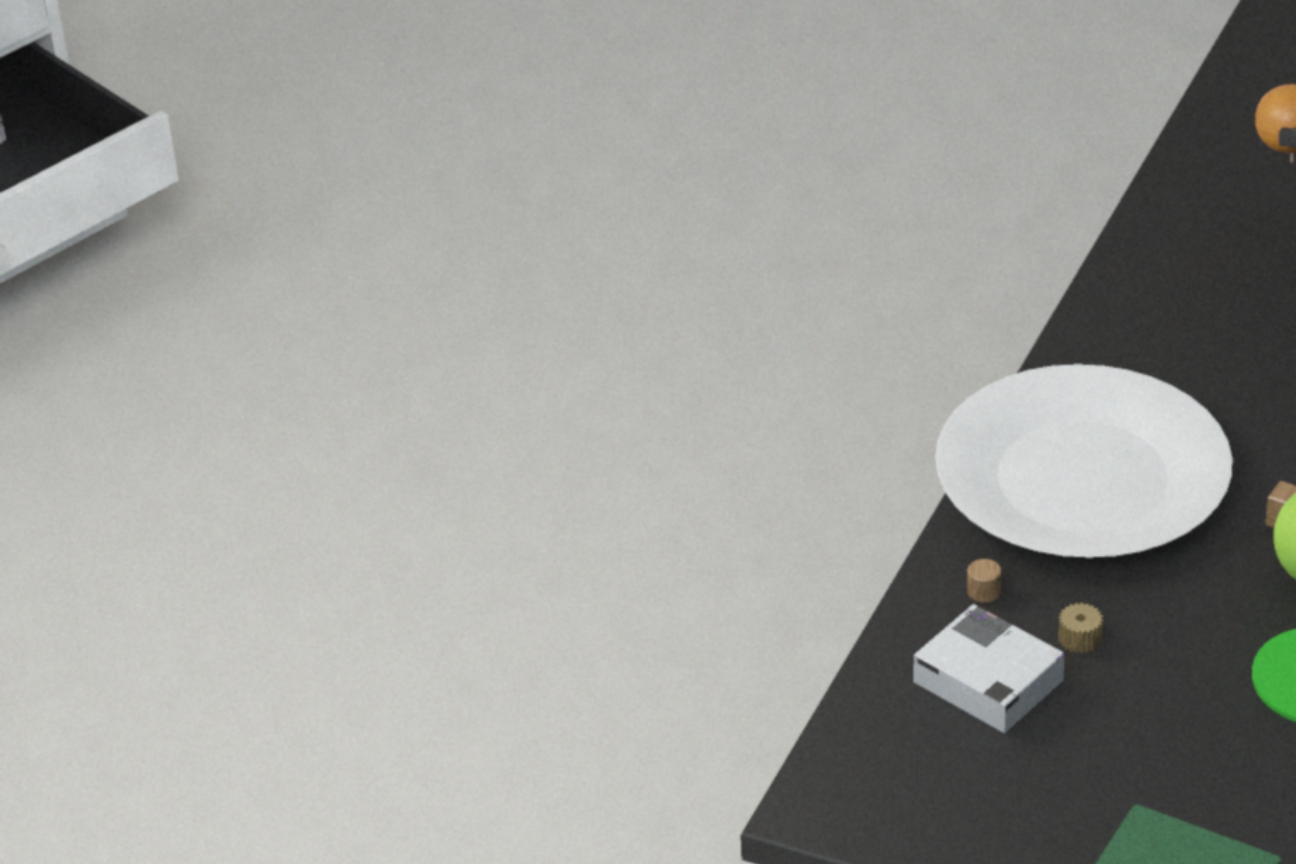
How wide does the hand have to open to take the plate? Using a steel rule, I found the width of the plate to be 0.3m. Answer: 0.3m
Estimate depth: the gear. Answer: 3.3m
